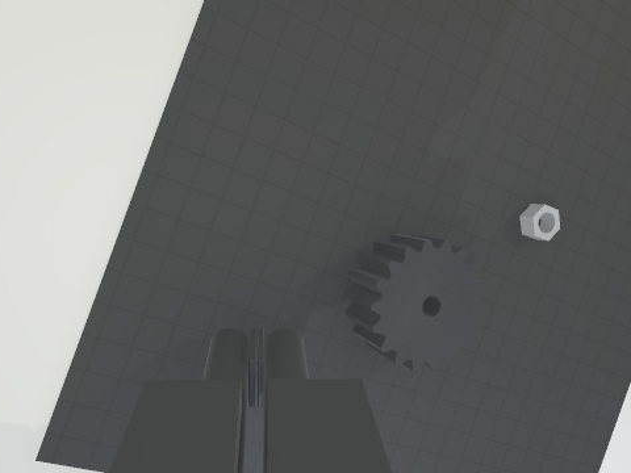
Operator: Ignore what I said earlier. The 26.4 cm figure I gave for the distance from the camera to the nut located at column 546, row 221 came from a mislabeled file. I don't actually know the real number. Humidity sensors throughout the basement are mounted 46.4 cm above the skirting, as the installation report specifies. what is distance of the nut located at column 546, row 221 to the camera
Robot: Looks like 20.3 cm.
